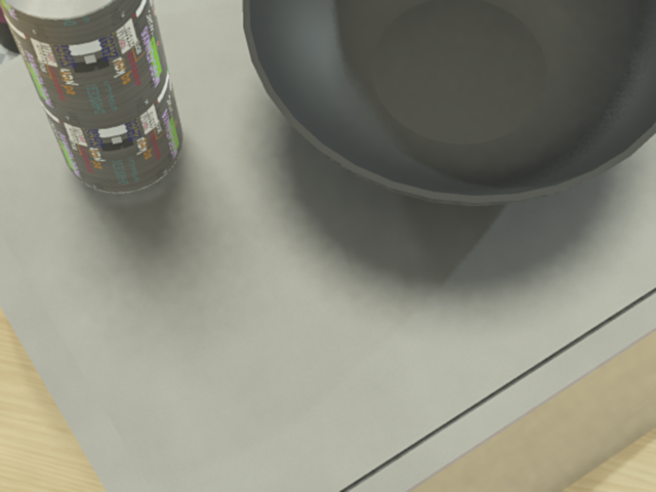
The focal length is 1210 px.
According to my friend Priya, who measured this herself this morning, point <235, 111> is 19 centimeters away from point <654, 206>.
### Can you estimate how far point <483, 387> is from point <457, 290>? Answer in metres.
0.044 m.

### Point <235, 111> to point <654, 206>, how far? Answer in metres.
0.19 m.

